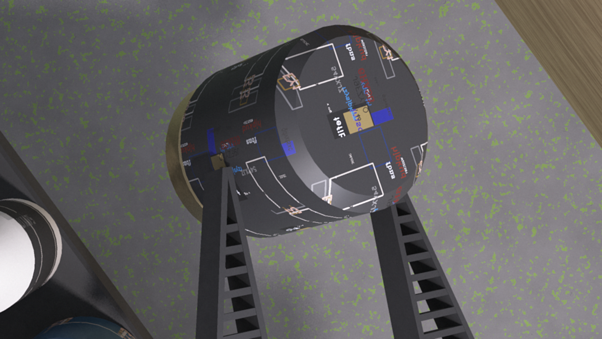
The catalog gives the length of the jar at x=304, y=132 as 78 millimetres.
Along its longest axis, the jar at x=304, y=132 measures 78 millimetres.
